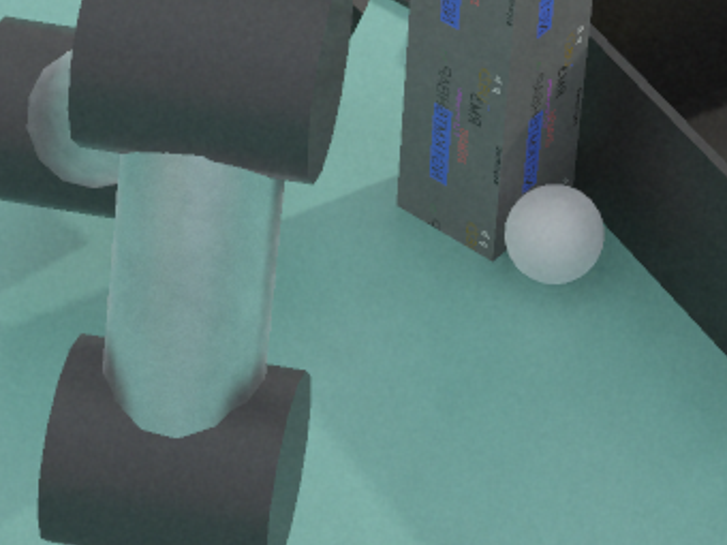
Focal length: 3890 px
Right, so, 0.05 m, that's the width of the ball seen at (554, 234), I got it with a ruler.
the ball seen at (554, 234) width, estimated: 0.05 m
